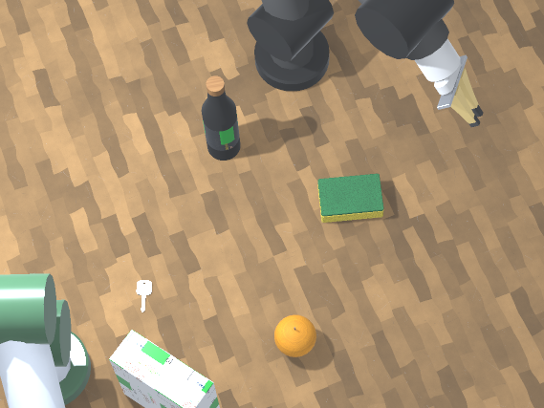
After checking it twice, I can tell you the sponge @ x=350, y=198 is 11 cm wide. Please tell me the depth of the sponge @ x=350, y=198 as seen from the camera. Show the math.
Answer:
Real size = 11.0 cm (from the question)
Edge pixels: (320, 200), (381, 195)
Size in the image = sqrt((381 - 320)^2 + (200 - 195)^2) = 61 px
Focal length: about 1410 px
Depth = focal length * real size / size in the image = 1410 * 11.0 / 61 = 254.3 cm
